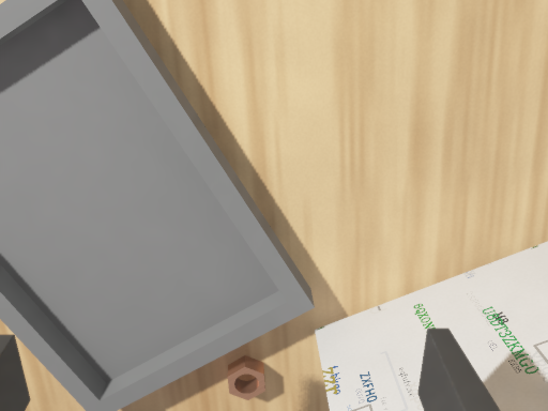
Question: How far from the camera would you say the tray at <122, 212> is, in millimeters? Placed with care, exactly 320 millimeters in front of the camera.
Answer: The answer is 320 millimeters.

